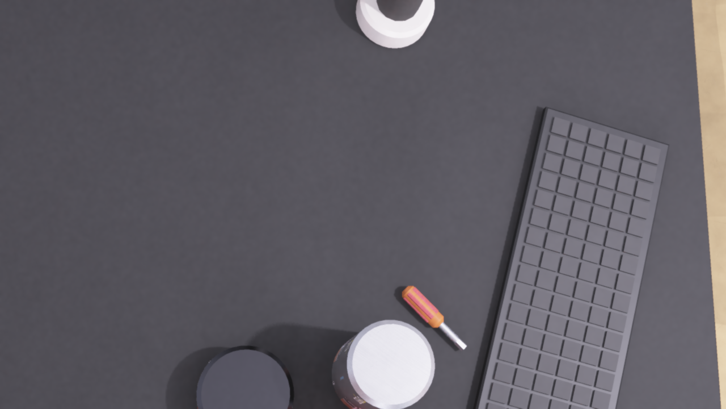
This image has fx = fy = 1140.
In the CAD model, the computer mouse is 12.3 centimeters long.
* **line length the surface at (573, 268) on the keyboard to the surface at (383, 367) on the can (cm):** 24.3
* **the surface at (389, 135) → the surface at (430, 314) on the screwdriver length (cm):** 17.9
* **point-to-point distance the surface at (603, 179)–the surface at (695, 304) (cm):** 15.1
